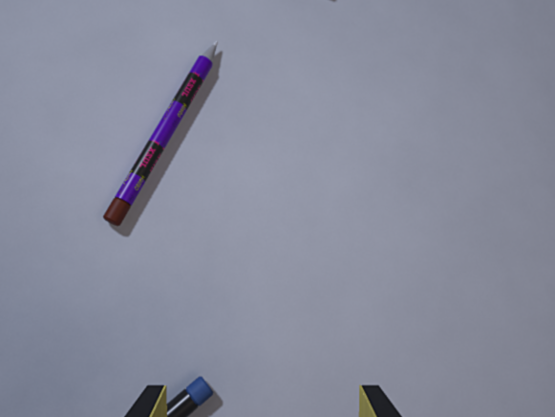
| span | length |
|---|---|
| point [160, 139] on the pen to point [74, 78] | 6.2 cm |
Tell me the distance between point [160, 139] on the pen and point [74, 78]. 6.2 cm
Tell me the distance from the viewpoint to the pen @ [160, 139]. roughly 23.6 cm
